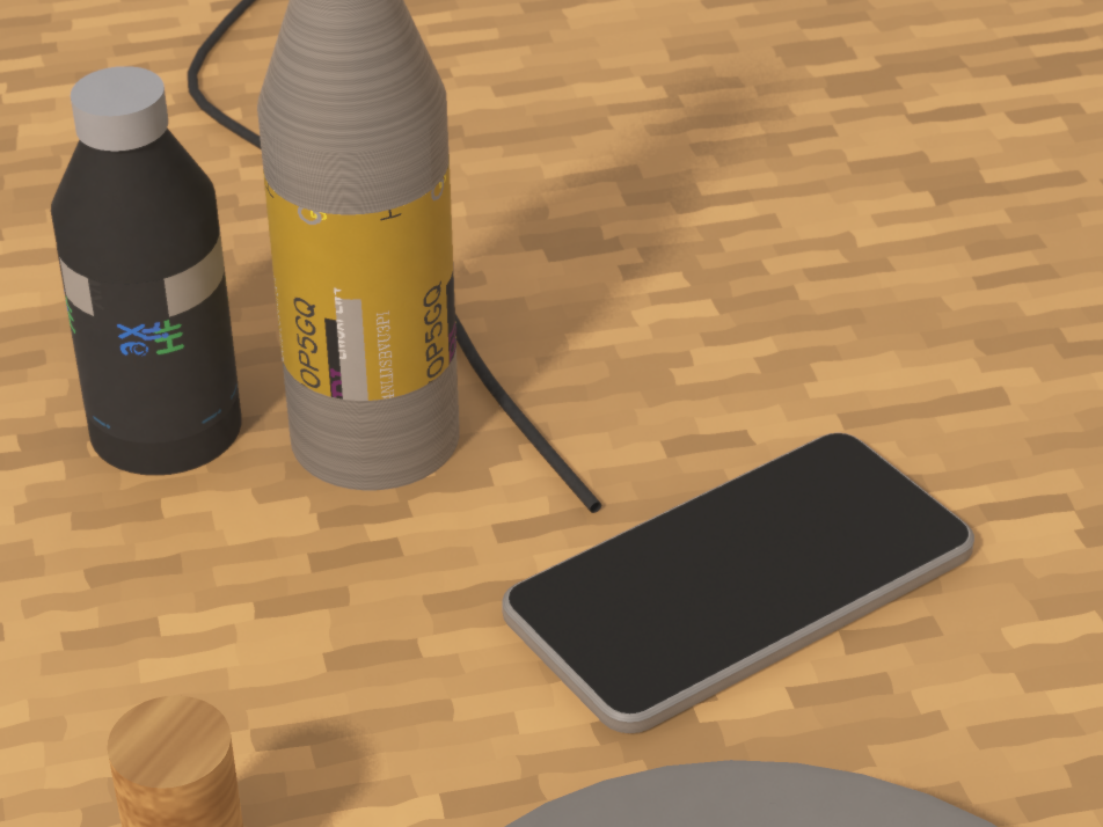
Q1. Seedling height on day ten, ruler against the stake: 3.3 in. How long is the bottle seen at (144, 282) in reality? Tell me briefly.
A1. close to 5.7 in

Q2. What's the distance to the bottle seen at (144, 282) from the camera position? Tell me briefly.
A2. Roughly 29.4 in from the viewpoint.

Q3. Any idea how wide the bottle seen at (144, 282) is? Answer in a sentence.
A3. I'd estimate 2.1 in.

